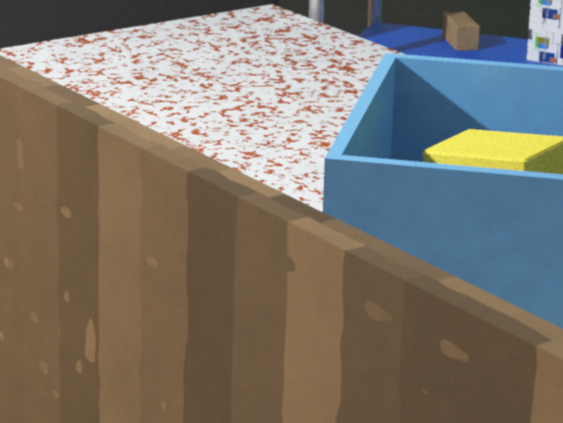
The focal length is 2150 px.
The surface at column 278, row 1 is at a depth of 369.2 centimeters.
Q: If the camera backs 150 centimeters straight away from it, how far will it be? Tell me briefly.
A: Going by the figure you gave, it's 519.2 centimeters.
